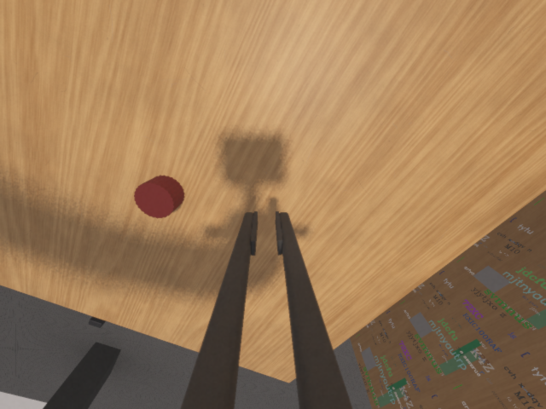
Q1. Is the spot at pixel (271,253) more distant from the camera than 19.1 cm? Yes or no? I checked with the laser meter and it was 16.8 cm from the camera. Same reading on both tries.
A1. No.

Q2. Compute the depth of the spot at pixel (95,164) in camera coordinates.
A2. 13.7 cm from the camera.

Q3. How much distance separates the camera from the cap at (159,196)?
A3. 12.8 cm.

